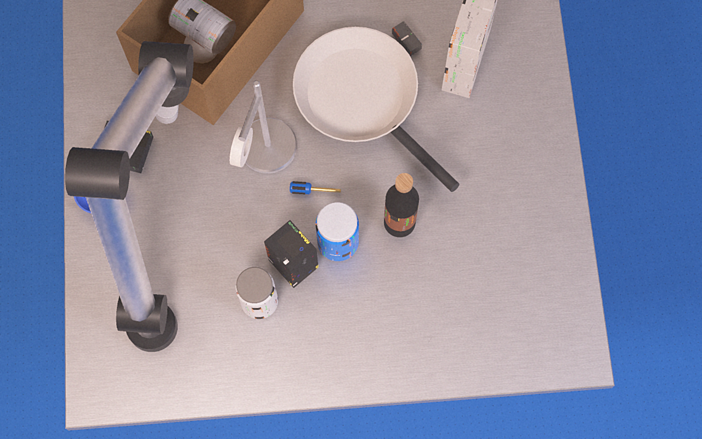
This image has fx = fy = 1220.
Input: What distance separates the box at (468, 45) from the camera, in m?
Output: Roughly 2.17 m.
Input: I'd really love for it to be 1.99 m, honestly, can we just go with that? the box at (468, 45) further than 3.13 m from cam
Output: no
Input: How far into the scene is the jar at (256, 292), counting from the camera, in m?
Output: Somewhere near 2.12 m.
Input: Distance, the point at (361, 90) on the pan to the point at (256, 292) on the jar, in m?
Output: Straight line: 0.49 m.
